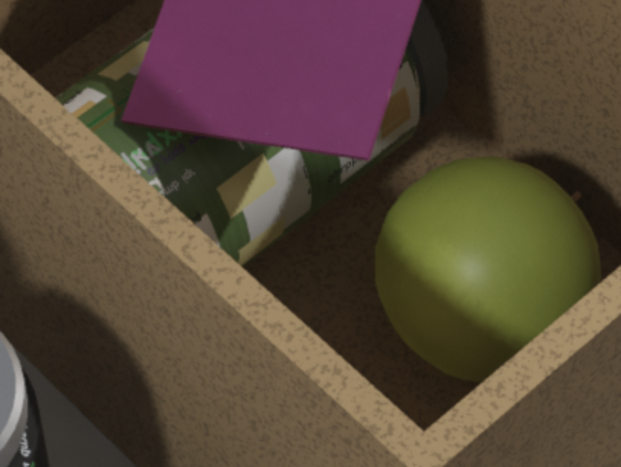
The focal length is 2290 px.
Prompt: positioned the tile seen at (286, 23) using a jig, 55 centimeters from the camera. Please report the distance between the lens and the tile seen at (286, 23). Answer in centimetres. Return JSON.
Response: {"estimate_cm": 55}

